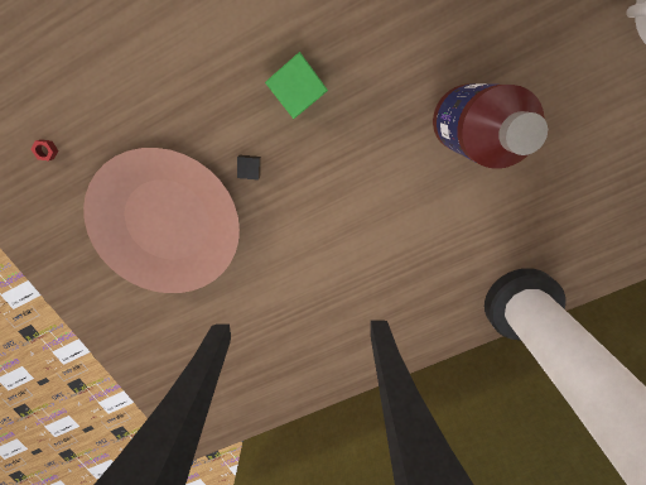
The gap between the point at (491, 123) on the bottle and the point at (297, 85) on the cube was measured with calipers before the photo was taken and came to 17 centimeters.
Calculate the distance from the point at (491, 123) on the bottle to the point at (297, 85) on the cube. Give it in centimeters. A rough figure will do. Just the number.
17

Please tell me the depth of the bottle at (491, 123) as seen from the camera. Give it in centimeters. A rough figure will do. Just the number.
31

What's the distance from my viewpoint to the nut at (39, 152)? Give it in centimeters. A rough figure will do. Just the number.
42

